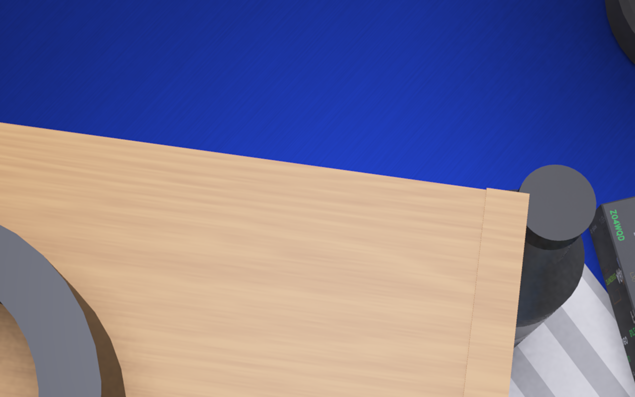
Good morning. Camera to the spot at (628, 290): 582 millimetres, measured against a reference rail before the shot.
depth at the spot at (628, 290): 582 millimetres
